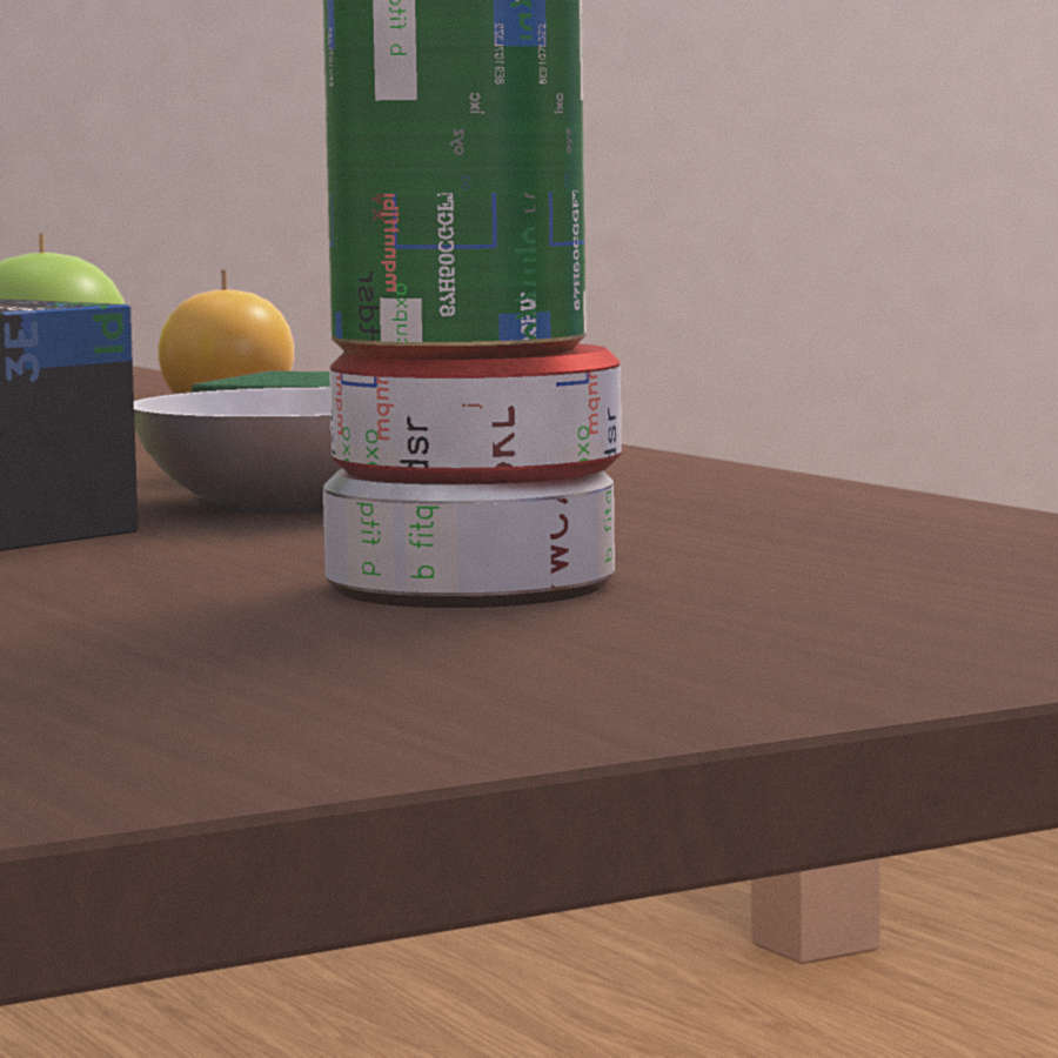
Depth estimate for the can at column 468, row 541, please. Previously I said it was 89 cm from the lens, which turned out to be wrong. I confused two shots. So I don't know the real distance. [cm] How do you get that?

Physical span ≈ 3.5 cm
Edges: (468, 607), (469, 484)
Apparent span = sqrt((469 - 468)^2 + (607 - 484)^2) = 123 px
Focal length ≈ 2920 px
Distance from the camera = focal length * physical span / apparent span = 2920 * 3.5 / 123 = 83.1 cm
